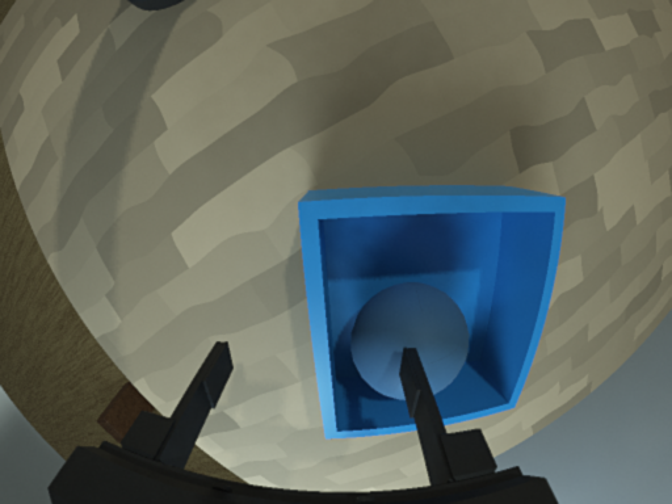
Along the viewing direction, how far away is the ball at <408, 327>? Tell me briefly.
In camera coordinates, the ball at <408, 327> has a depth of 12.9 cm.
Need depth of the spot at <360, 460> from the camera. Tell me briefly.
The spot at <360, 460> has a depth from the camera of 24.9 cm.
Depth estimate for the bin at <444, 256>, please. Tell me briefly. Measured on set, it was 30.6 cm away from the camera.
Measured from the camera, the bin at <444, 256> is 30.6 cm away.
